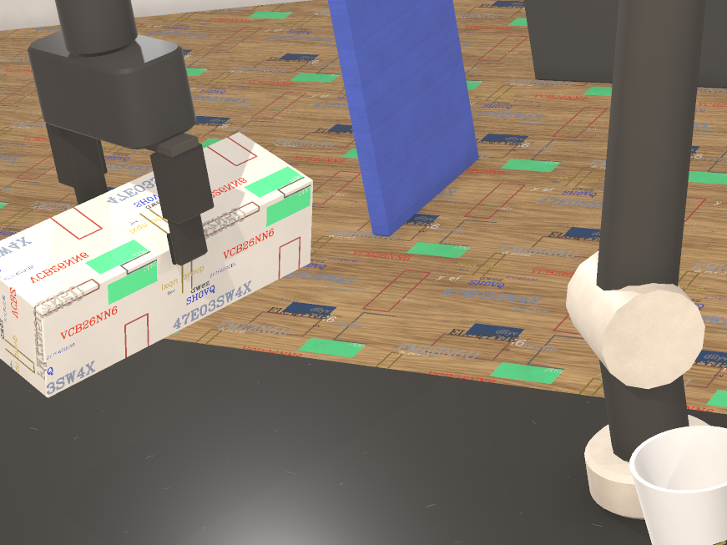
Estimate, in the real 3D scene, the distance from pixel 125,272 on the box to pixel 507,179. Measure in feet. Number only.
8.7
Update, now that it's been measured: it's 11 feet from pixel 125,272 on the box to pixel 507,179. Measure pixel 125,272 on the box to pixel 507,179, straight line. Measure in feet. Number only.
11
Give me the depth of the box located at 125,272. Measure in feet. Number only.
5.1
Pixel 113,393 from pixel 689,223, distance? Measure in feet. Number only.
8.2
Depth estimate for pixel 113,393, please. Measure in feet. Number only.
7.2
